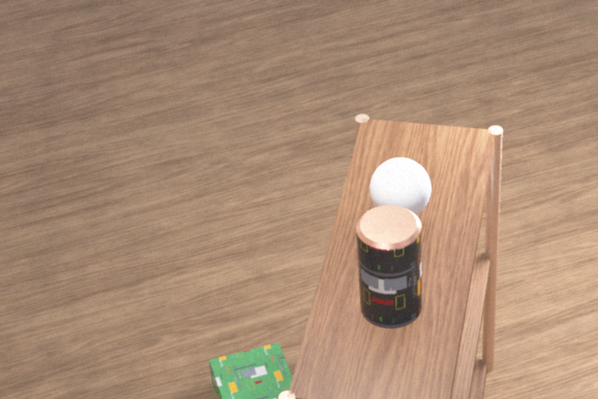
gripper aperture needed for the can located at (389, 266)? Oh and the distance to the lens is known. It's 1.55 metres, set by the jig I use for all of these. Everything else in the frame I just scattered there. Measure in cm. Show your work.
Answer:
Distance from the camera ≈ 155.0 cm, as given
Edge pixels: (358, 267), (420, 266)
Span in pixels = √((420 − 358)² + (267 − 266)²) = 62 px
Focal length ≈ 1510 px
Actual span = distance from the camera × span in pixels ÷ focal length = 155.0 × 62 ÷ 1510 = 6.4 cm
